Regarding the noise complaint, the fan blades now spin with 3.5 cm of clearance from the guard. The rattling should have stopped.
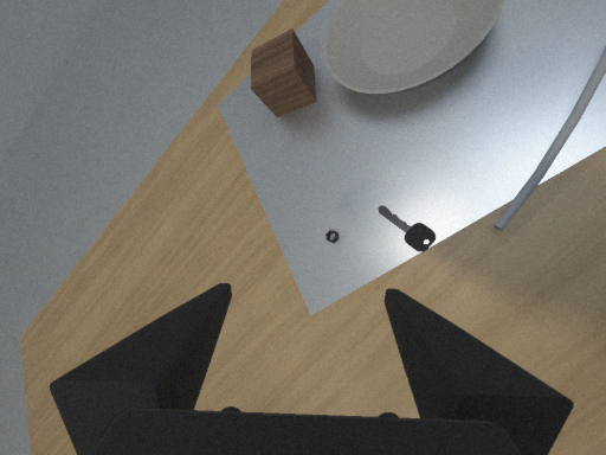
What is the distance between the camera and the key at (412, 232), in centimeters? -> 20.4
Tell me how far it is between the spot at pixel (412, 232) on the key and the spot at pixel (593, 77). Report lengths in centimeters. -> 14.4
